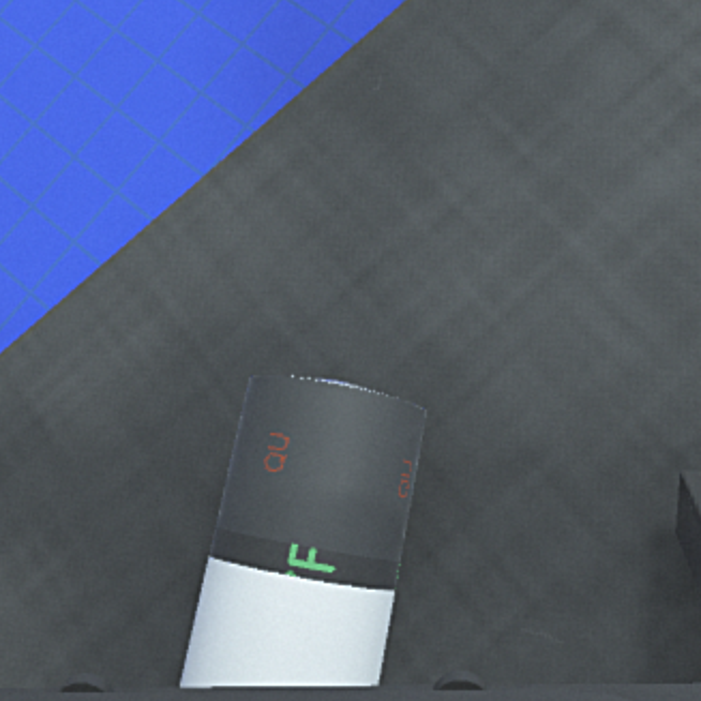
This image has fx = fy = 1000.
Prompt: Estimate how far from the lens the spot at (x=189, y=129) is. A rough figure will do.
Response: 0.18 m

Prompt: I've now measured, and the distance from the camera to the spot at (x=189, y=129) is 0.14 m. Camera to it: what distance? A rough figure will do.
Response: 0.14 m

